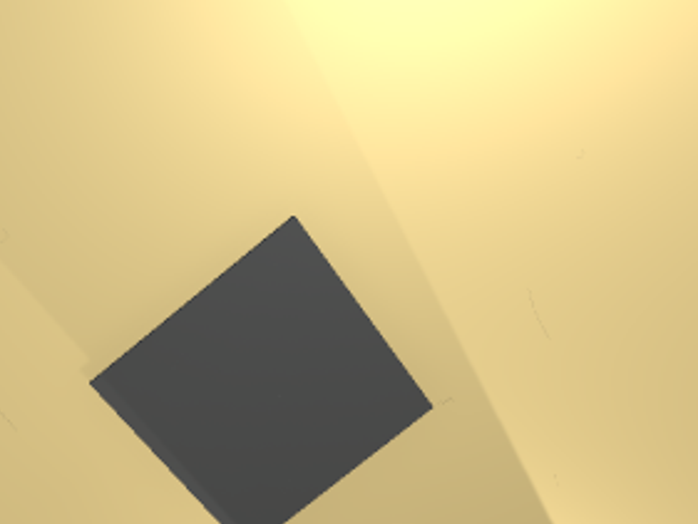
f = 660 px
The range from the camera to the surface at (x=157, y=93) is 0.18 m.
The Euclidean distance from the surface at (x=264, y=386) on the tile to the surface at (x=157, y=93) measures 0.09 m.
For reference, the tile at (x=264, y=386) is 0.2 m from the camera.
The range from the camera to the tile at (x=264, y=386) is 0.2 m.
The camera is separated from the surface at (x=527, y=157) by 0.22 m.
